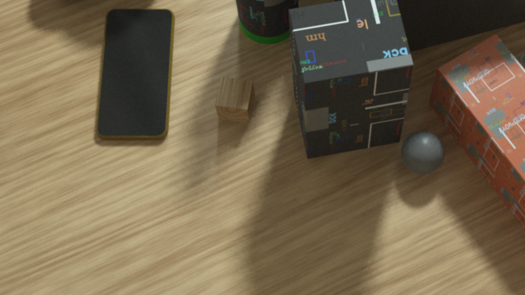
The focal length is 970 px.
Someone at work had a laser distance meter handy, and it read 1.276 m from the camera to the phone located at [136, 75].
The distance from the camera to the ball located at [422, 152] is 1.197 m.
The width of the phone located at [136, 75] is 0.093 m.
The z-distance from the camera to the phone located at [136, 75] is 1.276 m.
